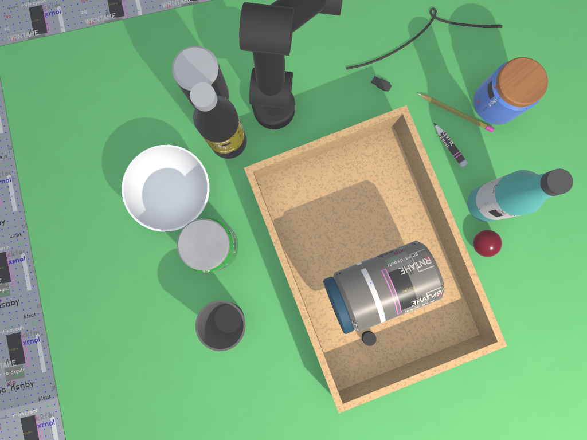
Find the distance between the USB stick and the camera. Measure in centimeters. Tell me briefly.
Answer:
The USB stick sits about 82.6cm away.
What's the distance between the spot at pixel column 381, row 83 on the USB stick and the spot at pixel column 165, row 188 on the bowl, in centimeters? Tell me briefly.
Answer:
roughly 39cm
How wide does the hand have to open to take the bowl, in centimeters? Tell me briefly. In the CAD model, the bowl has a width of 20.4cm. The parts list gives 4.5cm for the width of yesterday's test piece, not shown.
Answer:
20.4cm wide.
